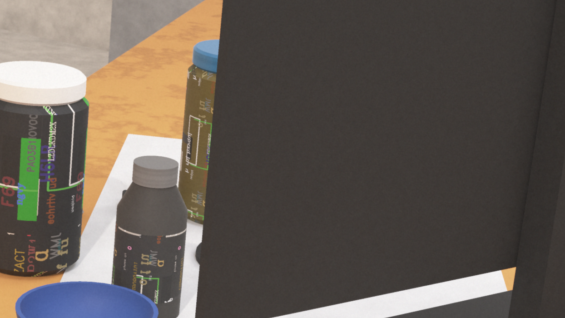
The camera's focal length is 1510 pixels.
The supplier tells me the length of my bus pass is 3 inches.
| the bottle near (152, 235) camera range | 39 inches |
